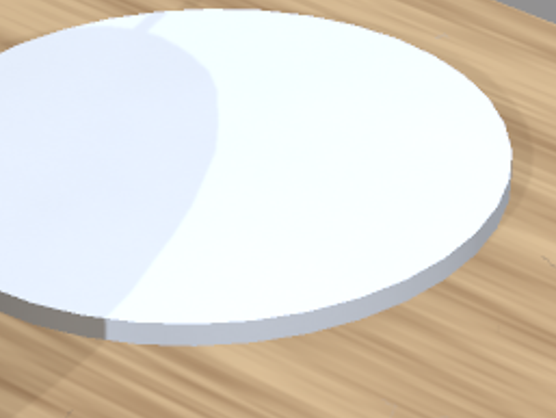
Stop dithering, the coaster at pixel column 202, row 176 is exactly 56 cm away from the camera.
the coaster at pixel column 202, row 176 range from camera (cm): 56
